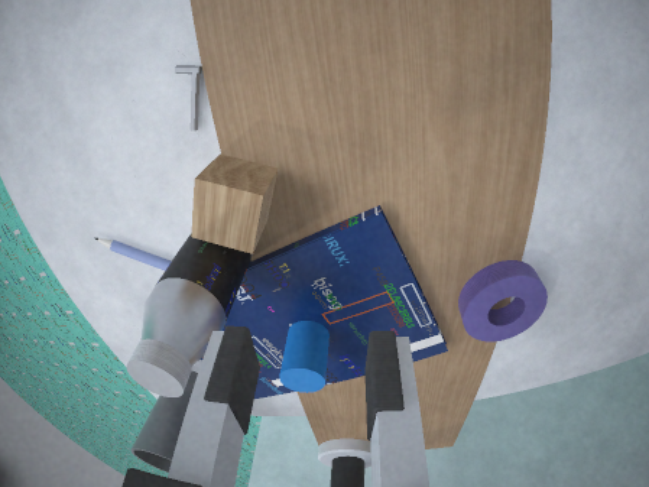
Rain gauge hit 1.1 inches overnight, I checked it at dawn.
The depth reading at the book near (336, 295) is 9.5 inches.
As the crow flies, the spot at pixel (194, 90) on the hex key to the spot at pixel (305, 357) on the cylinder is 7.5 inches.
